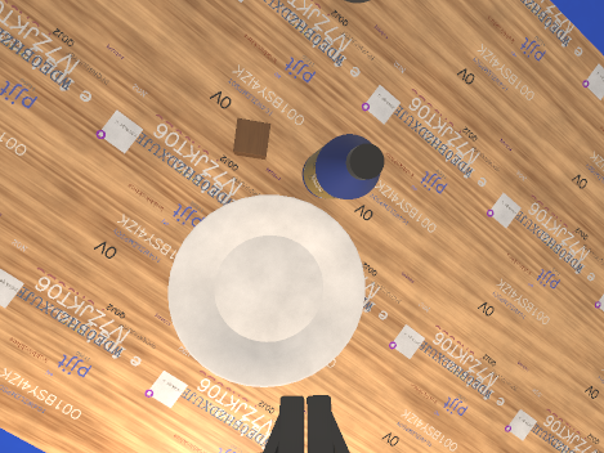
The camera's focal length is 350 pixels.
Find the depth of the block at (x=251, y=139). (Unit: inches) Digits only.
16.6
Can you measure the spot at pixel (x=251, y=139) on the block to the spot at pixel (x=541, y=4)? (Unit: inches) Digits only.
18
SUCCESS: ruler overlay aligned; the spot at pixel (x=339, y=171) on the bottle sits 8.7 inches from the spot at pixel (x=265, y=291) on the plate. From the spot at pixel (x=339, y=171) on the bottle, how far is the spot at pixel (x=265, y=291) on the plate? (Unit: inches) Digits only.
8.7
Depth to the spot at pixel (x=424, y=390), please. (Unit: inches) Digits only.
20.4
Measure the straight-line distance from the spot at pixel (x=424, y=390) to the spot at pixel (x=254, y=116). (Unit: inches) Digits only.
18
